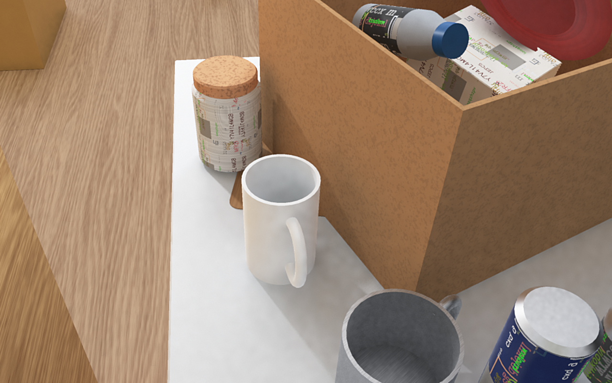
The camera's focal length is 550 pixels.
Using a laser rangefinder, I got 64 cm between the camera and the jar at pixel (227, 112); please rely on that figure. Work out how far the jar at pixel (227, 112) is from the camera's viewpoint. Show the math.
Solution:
Distance ≈ 64.0 cm (from the question)
Answer: 64.0 cm
